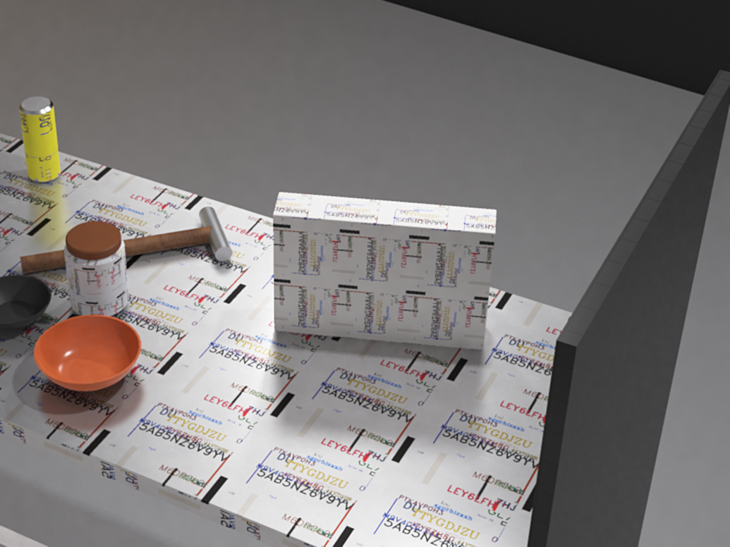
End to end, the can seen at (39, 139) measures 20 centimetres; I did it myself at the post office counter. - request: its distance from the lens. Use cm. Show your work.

Physical size = 20.0 cm (given)
Edges: (35, 96), (44, 182)
Size in pixels = sqrt((44 - 35)^2 + (182 - 96)^2) = 86 px
Focal length ≈ 1430 px
Distance from the camera = focal length * physical size / size in pixels = 1430 * 20.0 / 86 = 332.6 cm
